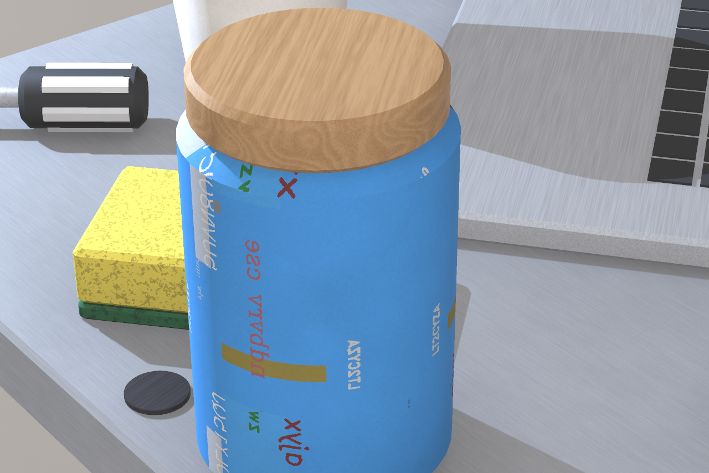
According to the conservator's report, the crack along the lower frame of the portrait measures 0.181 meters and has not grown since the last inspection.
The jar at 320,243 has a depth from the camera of 0.449 meters.
